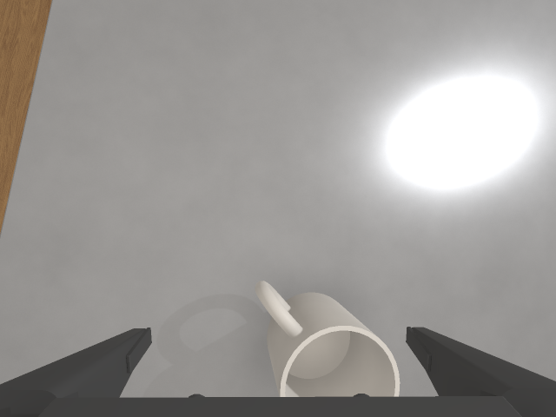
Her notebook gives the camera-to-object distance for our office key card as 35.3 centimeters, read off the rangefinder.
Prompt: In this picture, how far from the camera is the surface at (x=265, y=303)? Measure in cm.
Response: 20.1 centimeters

